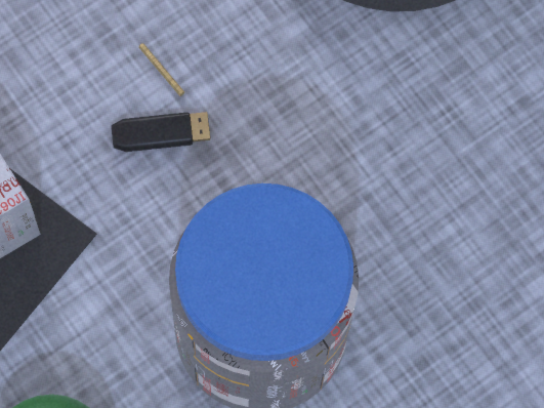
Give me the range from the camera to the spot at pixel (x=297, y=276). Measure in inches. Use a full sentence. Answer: The camera is separated from the spot at pixel (x=297, y=276) by 32.6 inches.
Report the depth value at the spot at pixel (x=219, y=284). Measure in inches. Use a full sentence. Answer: Along the camera's viewing axis, the spot at pixel (x=219, y=284) is 32.6 inches out.
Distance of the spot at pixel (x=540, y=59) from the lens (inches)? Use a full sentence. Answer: Seen from the camera, the spot at pixel (x=540, y=59) lies at a depth of 38.8 inches.
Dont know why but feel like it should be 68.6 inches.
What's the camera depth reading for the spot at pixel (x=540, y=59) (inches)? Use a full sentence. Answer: The spot at pixel (x=540, y=59) has a depth from the camera of 38.8 inches.
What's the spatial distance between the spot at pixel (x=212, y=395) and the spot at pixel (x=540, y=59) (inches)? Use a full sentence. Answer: The 3D distance between the spot at pixel (x=212, y=395) and the spot at pixel (x=540, y=59) comes to 9.5 inches.
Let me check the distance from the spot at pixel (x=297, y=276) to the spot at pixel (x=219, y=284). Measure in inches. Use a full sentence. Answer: The vector from the spot at pixel (x=297, y=276) to the spot at pixel (x=219, y=284) has a length of 1.3 inches.
